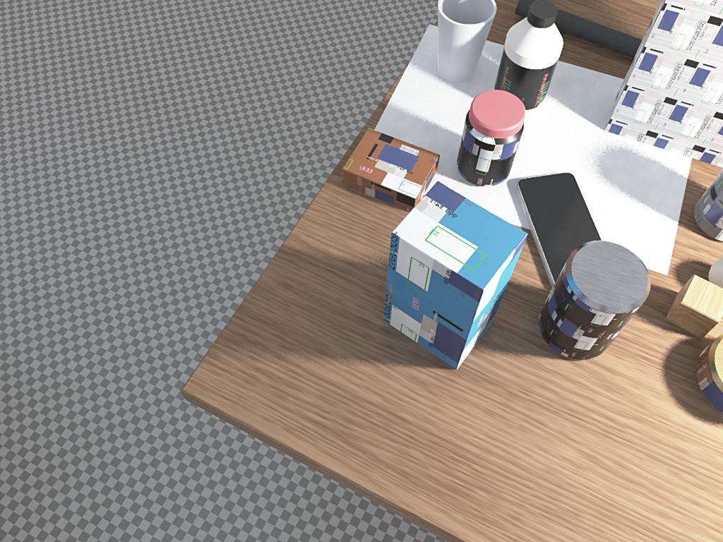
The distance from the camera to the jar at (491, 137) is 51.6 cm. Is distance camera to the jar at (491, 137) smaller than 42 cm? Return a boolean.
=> False
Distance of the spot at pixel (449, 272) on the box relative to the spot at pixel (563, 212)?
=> 19.4 cm
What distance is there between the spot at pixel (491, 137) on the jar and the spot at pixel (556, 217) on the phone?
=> 8.6 cm
